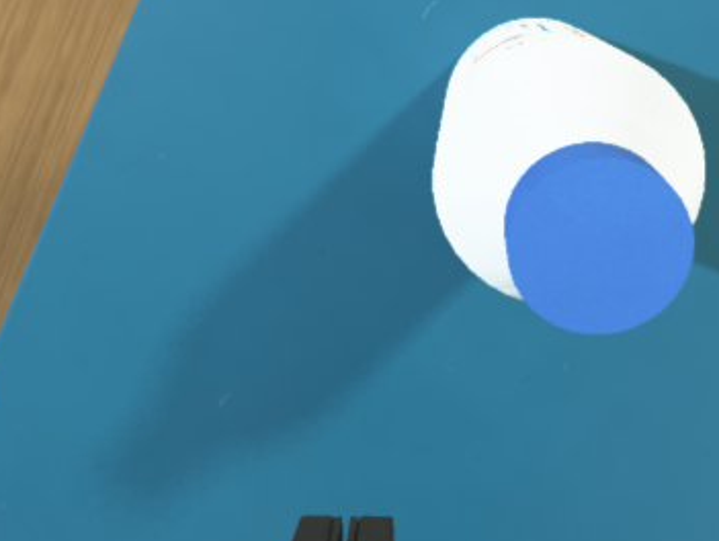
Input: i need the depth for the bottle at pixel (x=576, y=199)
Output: 12.9 centimeters
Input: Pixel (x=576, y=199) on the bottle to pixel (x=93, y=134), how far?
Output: 20.8 centimeters
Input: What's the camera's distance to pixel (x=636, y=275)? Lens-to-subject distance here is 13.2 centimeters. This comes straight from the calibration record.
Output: 13.2 centimeters
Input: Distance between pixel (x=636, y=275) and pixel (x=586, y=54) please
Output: 5.3 centimeters
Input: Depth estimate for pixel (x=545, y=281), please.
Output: 13.4 centimeters
